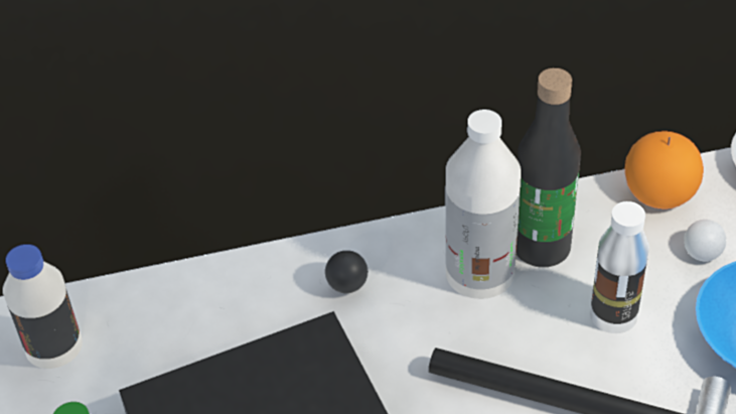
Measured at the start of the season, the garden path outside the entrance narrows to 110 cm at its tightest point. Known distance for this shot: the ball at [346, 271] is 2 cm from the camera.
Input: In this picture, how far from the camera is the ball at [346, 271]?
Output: That 2 cm doesn't fit this picture. I'd estimate 135 cm.
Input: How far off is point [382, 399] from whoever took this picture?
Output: About 130 cm
